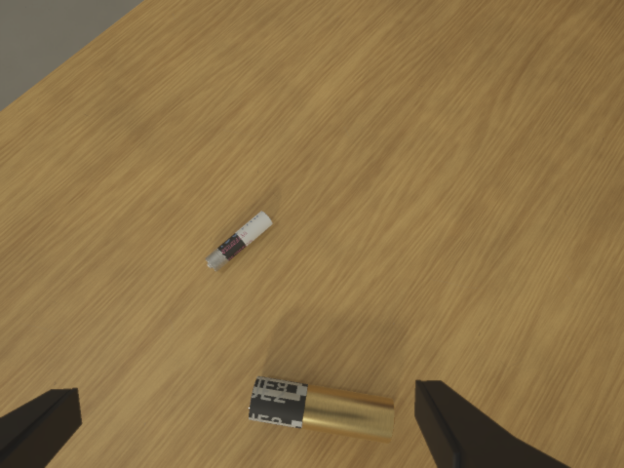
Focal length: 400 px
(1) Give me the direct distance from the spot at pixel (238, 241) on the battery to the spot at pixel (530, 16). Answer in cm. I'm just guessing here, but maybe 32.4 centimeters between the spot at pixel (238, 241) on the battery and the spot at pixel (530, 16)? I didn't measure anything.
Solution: 28.4
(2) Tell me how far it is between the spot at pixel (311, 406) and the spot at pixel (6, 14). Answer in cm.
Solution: 141.9
